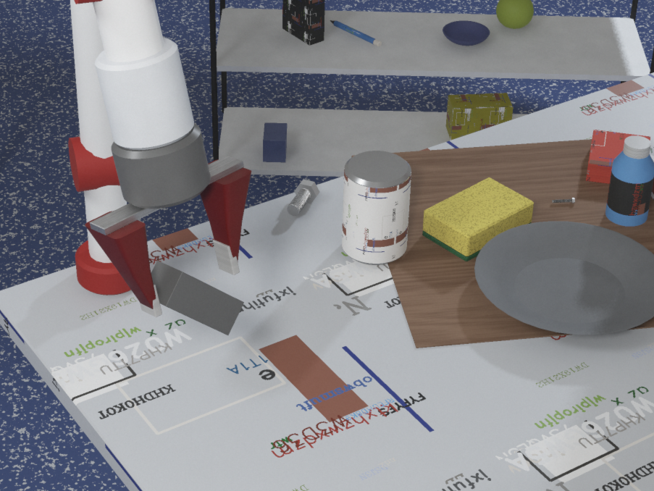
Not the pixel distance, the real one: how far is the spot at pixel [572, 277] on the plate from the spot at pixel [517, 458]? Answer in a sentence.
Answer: I get 0.3 meters.
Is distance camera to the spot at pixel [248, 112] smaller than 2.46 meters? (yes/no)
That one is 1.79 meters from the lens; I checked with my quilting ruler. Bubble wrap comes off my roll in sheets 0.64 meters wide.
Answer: Yes.
